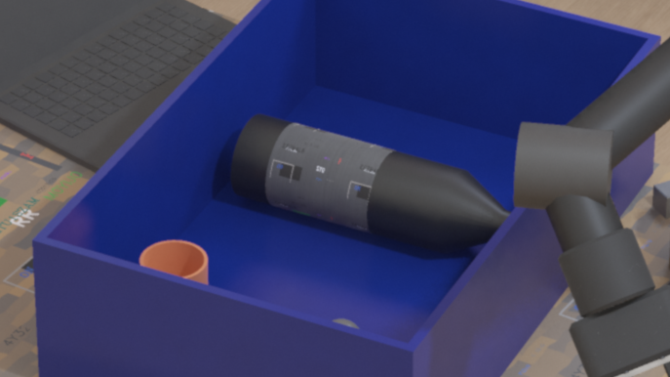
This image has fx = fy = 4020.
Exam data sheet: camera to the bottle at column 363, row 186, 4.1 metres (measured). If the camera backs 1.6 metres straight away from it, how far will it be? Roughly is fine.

5.7 metres

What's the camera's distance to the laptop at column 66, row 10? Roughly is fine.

~4.4 metres

